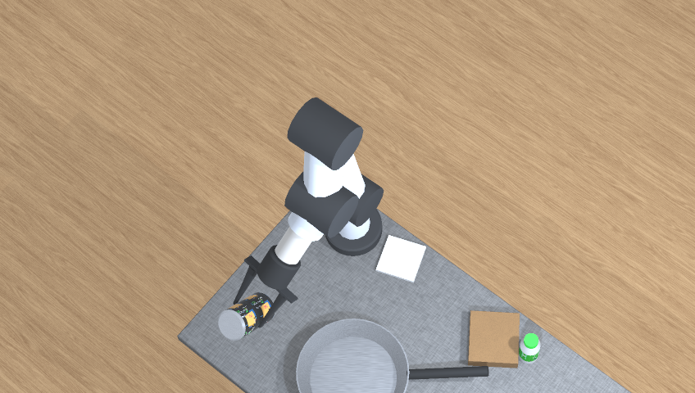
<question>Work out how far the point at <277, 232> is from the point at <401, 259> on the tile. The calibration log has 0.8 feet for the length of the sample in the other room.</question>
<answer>0.9 feet</answer>
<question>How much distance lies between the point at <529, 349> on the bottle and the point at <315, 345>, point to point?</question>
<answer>1.5 feet</answer>
